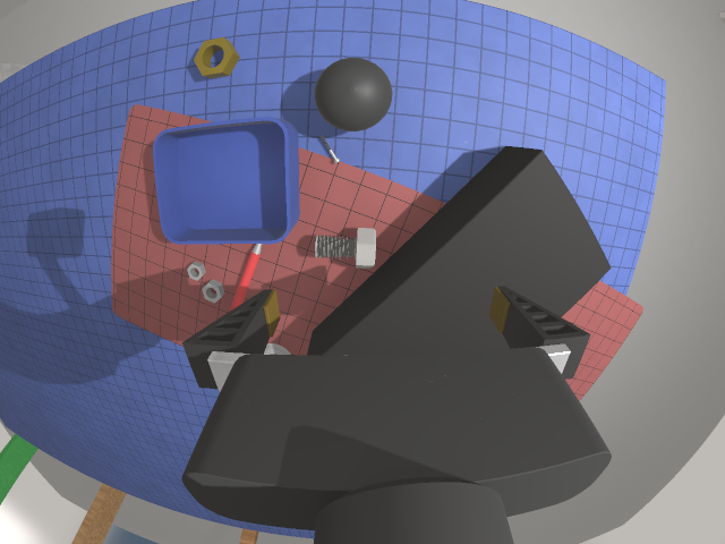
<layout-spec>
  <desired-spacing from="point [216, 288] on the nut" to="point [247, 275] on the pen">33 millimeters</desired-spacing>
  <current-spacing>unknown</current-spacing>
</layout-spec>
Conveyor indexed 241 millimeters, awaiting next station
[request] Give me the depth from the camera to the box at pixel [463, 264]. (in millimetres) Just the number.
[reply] 224
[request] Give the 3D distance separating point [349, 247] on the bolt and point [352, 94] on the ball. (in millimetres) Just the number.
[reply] 123
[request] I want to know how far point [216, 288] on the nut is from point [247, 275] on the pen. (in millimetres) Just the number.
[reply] 37
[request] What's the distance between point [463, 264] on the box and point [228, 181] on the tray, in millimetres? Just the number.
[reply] 207
